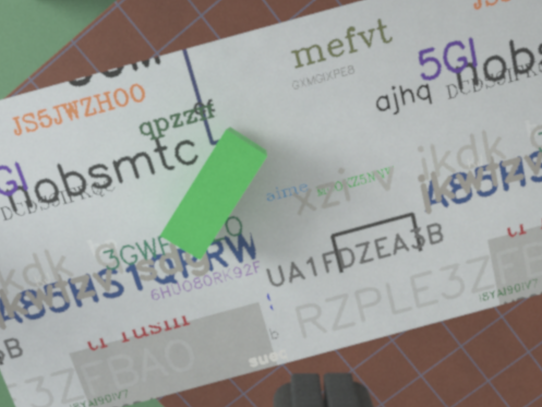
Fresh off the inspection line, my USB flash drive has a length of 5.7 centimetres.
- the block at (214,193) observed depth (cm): 34.2
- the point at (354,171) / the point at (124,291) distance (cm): 21
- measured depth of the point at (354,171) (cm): 38.9
